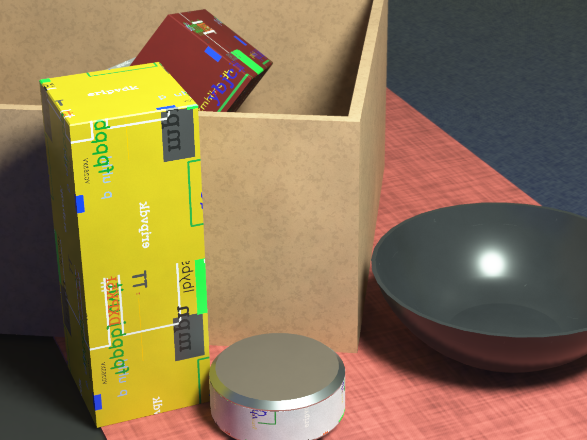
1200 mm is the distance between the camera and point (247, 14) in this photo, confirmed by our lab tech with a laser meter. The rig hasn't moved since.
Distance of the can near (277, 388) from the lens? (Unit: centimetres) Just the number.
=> 88.3
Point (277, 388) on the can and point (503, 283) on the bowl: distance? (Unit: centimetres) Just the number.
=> 24.1
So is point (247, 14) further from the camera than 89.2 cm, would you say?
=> yep
